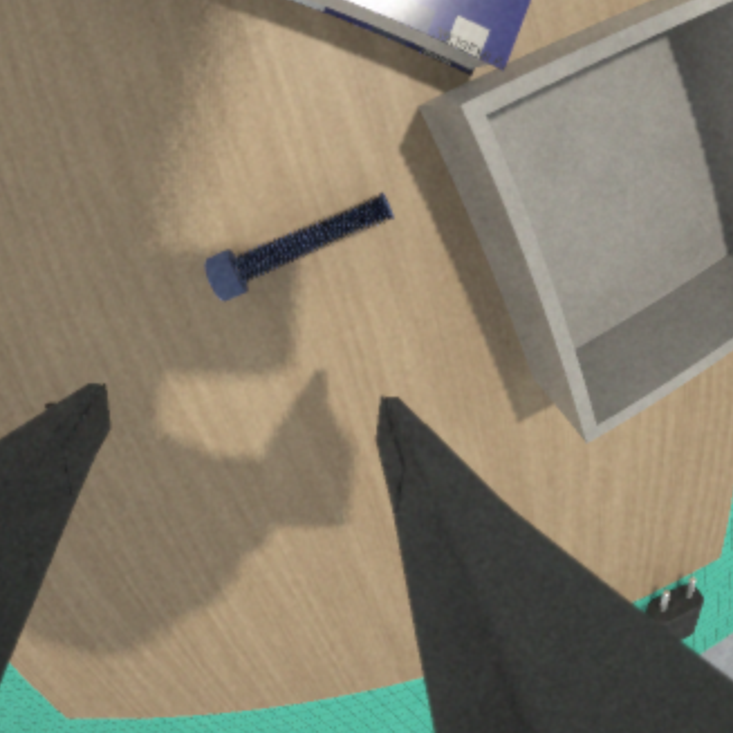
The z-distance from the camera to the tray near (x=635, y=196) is 7.5 inches.
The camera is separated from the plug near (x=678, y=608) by 11.5 inches.
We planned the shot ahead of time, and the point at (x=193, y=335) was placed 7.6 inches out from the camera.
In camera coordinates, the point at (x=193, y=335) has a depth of 7.6 inches.
